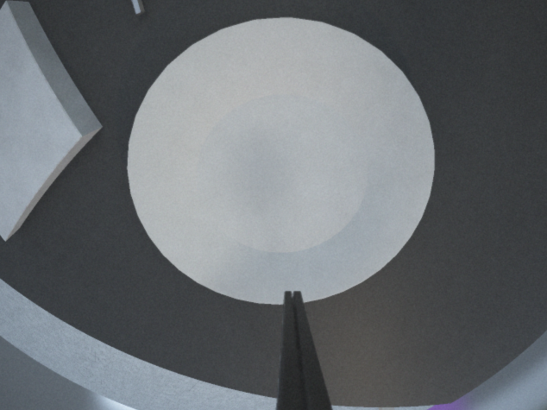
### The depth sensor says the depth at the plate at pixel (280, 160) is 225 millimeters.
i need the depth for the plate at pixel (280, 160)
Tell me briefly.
225 millimeters, going by the figure you gave.

